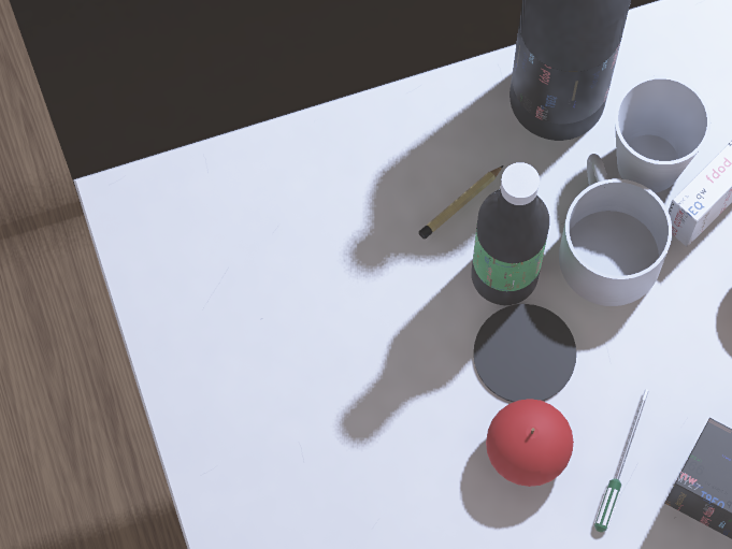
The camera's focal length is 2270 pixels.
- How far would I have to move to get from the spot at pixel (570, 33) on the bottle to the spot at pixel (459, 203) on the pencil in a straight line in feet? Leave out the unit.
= 0.8
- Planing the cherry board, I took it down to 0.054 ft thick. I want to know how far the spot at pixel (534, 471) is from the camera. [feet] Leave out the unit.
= 6.2
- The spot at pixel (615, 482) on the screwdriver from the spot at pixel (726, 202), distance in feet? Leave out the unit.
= 0.9
